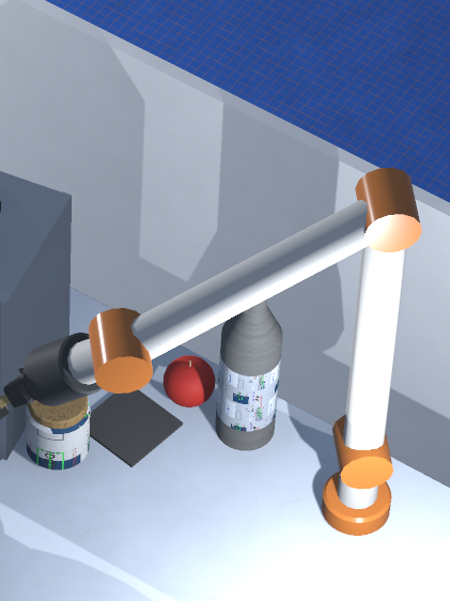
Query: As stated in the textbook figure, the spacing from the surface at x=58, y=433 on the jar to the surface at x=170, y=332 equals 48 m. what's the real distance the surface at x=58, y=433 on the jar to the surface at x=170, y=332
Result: It looks closer to 48 cm, so I'd double-check that 48 m.
